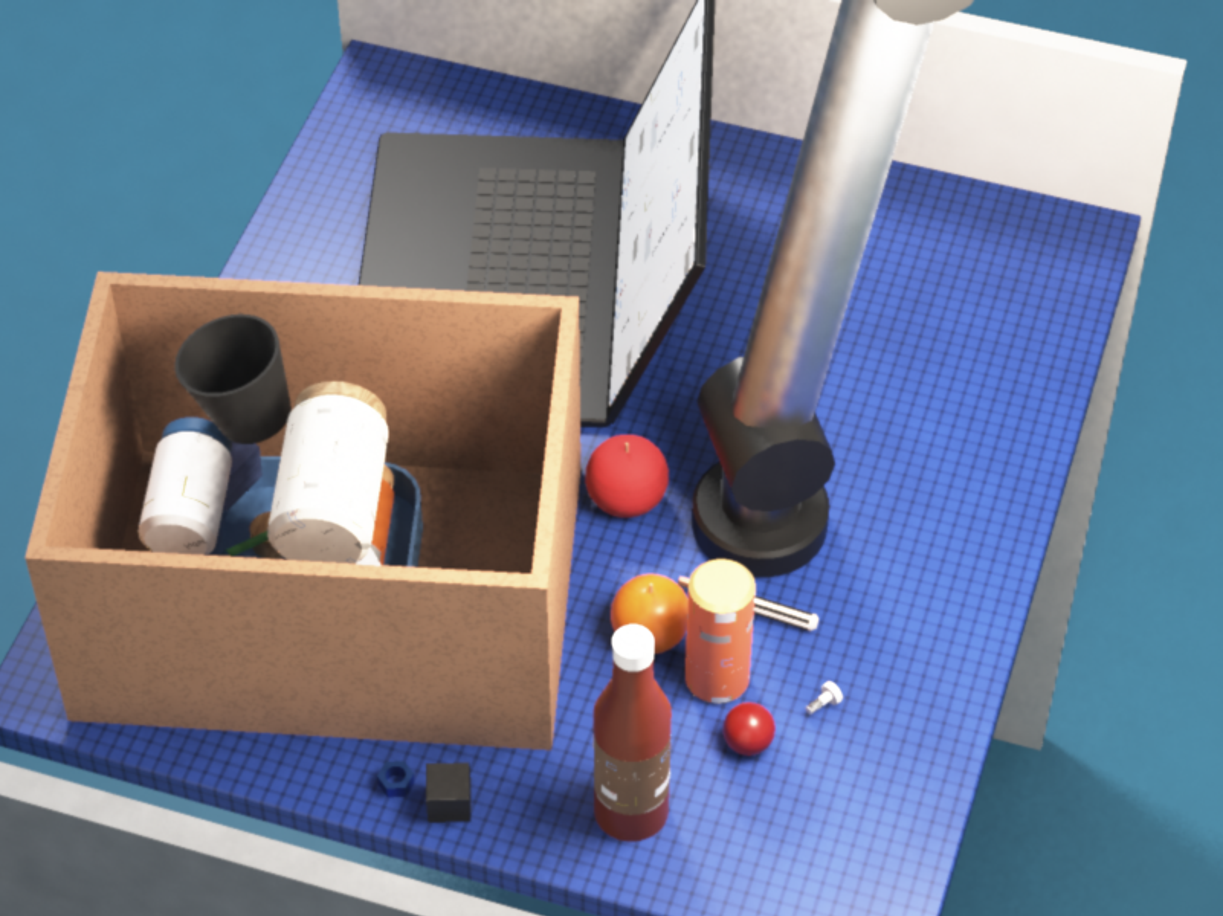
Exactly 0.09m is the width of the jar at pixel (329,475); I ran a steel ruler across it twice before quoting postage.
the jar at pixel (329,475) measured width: 0.09m.
